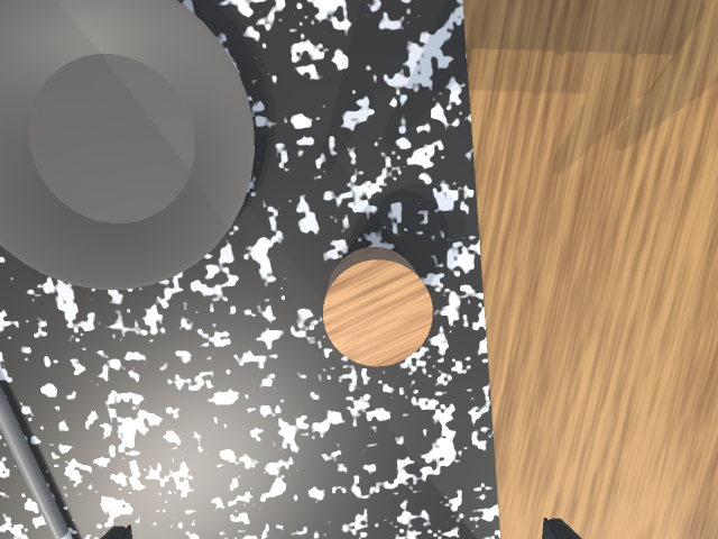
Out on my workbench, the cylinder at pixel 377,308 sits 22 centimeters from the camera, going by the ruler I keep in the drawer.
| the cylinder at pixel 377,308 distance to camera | 22 centimeters |
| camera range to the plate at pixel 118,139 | 24.6 centimeters |
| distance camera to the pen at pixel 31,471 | 27.2 centimeters |
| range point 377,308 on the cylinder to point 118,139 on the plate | 15.2 centimeters |
